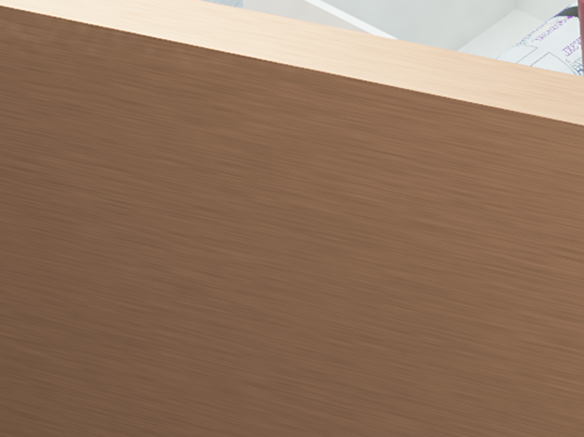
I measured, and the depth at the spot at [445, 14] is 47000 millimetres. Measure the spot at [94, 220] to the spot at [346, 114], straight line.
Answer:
107 millimetres.
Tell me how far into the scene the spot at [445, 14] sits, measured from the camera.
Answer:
I think there's been a mix-up: it looks like 1406 millimetres, not 47000 millimetres.
